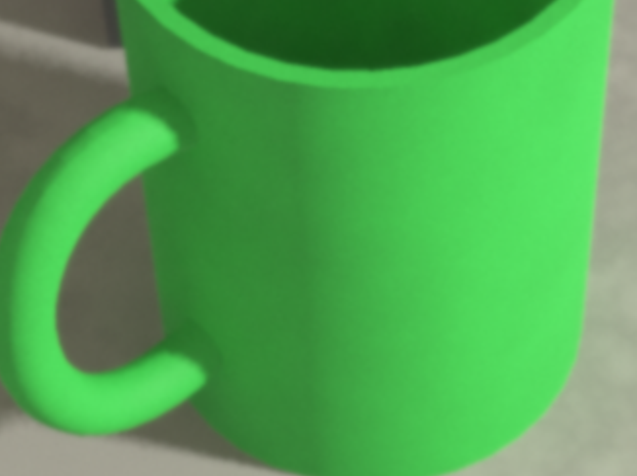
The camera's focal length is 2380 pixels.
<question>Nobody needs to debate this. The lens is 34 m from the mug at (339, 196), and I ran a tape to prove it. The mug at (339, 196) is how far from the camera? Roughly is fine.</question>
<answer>It looks closer to 34 cm, so I'd double-check that 34 m.</answer>
